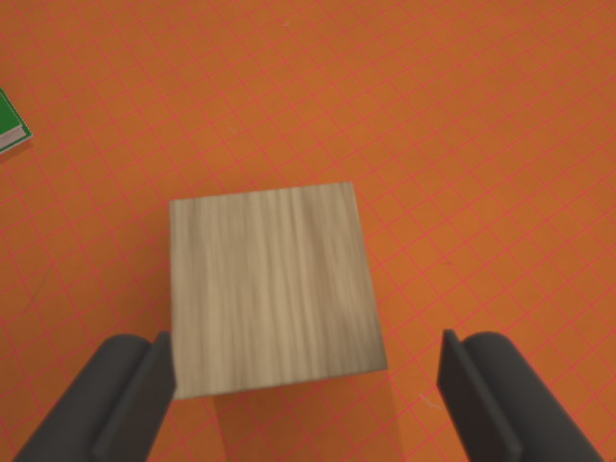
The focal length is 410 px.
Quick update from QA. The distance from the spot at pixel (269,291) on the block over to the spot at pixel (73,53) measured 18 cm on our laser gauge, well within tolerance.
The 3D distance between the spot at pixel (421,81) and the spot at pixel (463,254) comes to 9.3 cm.
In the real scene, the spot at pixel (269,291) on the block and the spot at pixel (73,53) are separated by 18 cm, point to point.
